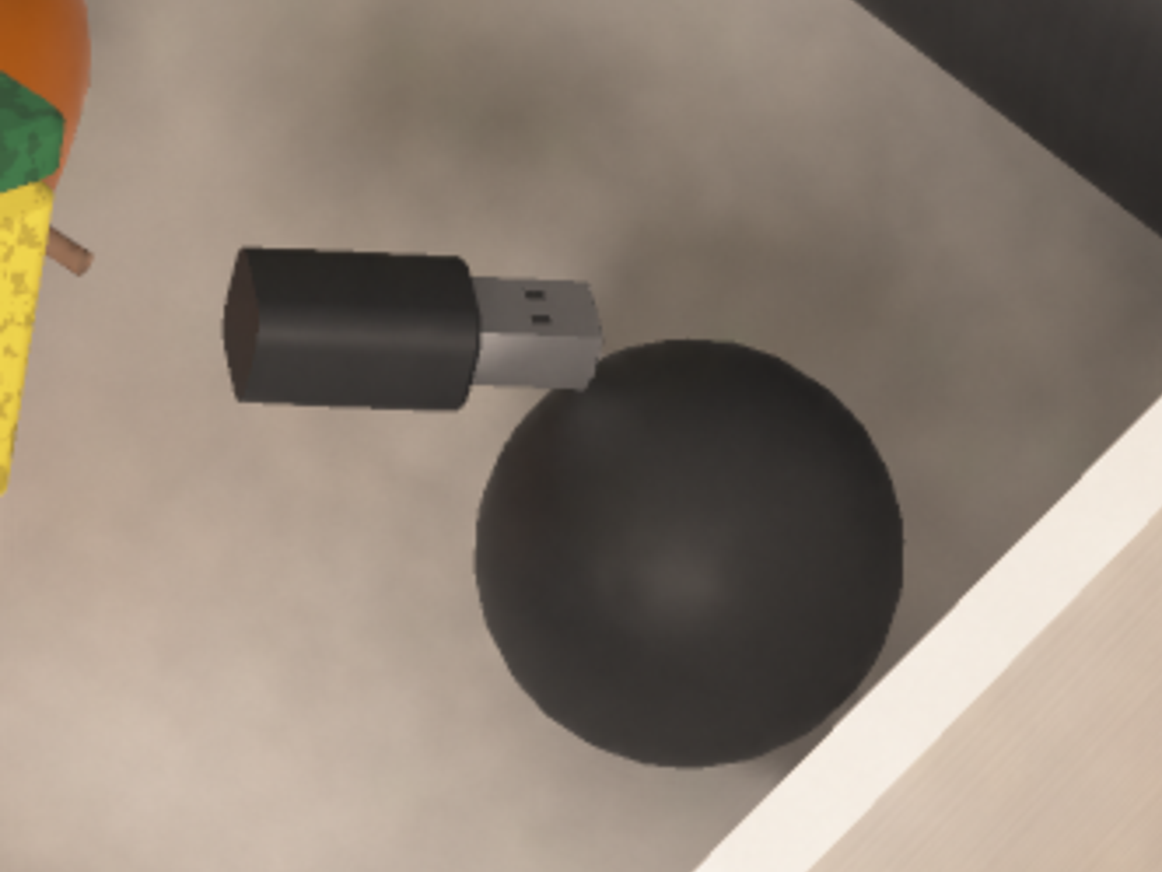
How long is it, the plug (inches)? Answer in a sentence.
That's around 1.3 in.
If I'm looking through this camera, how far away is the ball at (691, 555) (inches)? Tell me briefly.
Estimated at 35.4 in.
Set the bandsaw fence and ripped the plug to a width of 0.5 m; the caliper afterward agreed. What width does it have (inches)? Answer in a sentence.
I think there's been a mix-up: it looks like 0.5 in, not 0.5 m.
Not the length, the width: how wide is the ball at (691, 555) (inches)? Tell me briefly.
Somewhere near 1.5 in.
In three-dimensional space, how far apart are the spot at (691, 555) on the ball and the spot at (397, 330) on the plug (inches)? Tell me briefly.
About 1.3 in.
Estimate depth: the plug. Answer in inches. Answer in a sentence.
It's roughly 35.4 in from the lens.
